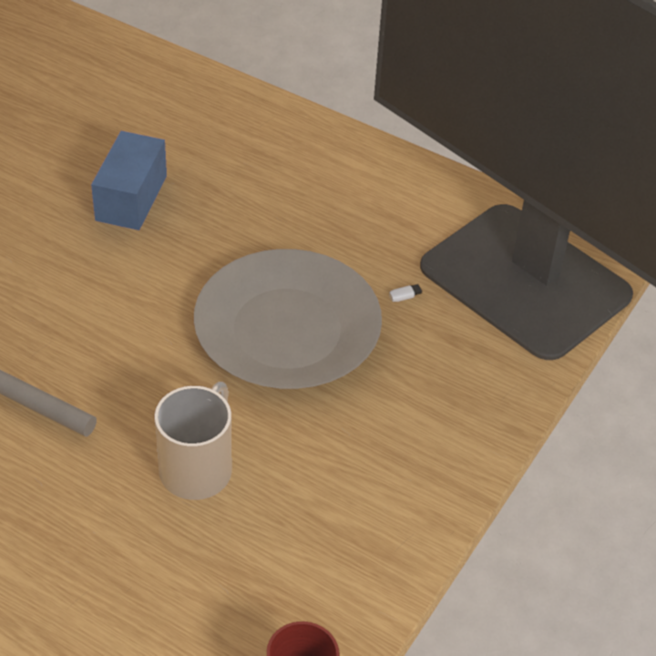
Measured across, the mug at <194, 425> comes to 0.08m.
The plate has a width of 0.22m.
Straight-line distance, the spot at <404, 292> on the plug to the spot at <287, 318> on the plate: 0.15m.
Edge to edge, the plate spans 0.22m.
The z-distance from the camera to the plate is 1.76m.
